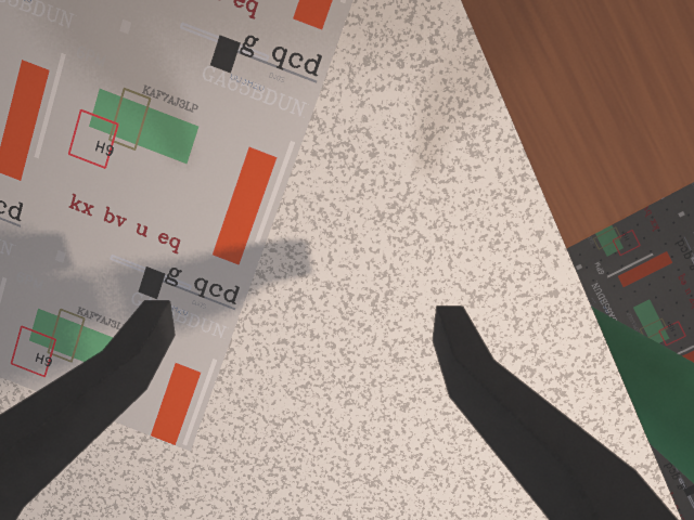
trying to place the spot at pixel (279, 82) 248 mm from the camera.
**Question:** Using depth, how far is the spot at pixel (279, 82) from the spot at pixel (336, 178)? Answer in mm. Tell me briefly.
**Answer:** That's roughly 51 mm.

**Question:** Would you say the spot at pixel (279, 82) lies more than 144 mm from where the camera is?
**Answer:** yes

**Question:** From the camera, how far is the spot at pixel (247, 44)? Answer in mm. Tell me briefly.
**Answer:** About 224 mm from the camera.

